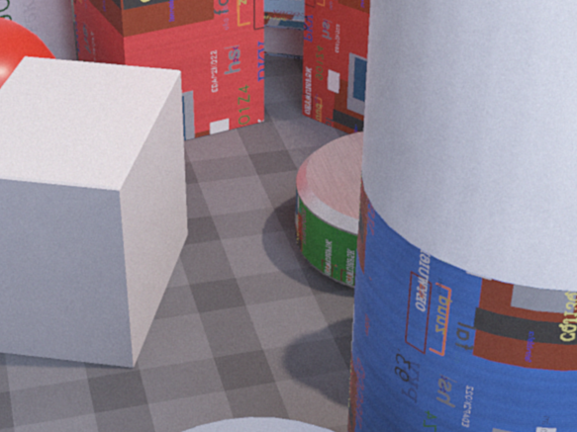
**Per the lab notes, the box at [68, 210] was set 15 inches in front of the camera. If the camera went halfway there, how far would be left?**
7.5 inches

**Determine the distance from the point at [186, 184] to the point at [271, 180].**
1.4 inches

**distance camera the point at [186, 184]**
20.1 inches

